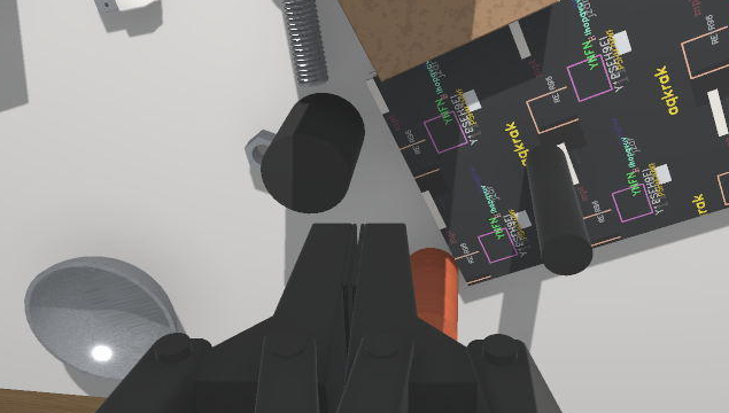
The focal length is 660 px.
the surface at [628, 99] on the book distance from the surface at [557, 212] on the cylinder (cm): 8.2
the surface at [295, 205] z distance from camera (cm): 32.4
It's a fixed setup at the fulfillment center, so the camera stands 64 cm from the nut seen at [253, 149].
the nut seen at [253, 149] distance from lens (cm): 64
